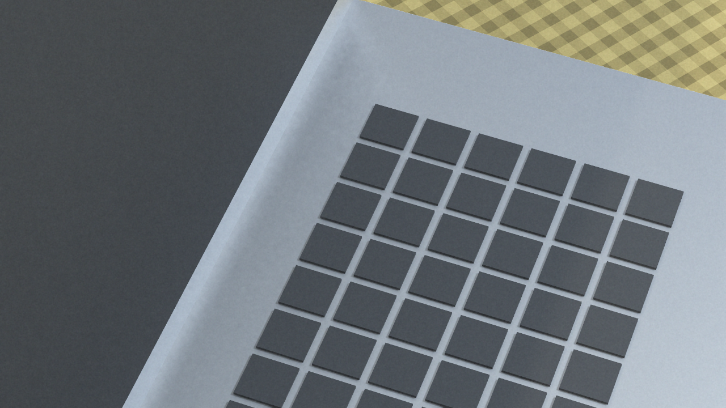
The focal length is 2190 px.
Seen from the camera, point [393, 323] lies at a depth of 705 millimetres.
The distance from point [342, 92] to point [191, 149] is 87 millimetres.
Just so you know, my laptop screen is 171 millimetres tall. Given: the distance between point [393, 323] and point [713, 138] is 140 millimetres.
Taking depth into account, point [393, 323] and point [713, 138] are 140 millimetres apart.
